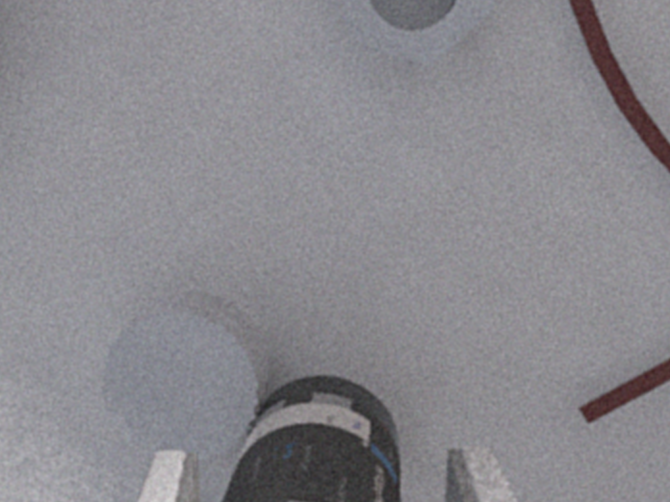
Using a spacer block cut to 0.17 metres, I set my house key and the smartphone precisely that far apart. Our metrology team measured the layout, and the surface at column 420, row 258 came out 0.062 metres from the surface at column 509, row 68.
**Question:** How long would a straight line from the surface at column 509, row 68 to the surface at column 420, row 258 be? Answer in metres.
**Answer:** 0.062

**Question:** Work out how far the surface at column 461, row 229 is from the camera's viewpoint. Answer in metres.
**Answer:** 0.247

